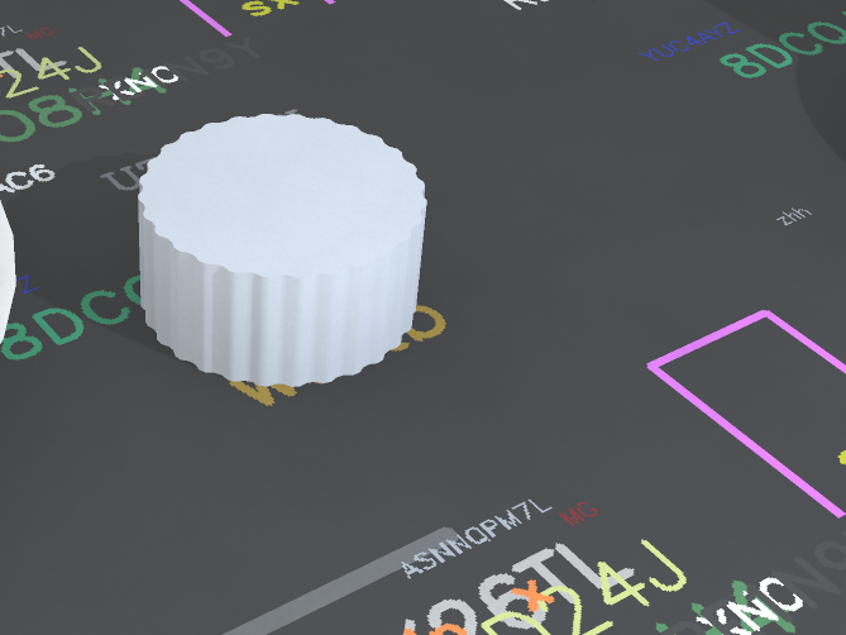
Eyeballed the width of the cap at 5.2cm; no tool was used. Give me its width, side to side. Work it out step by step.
Depth ≈ 35.6 cm
Edges: (139, 244), (420, 255)
Size in pixels = √((420 − 139)² + (255 − 244)²) = 281 px
Focal length ≈ 1780 px
Actual size = depth × size in pixels / focal length = 35.6 × 281 / 1780 = 5.6 cm
